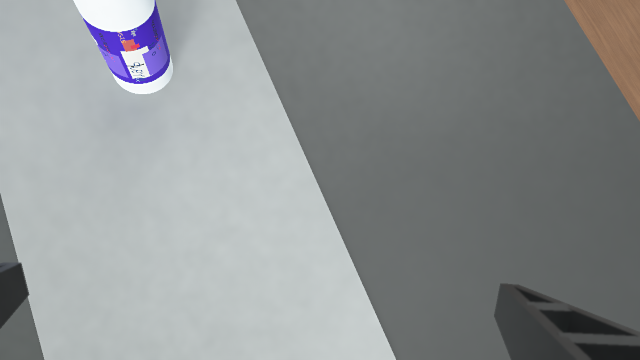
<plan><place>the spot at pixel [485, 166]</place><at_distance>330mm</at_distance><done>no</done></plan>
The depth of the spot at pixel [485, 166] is 362mm.
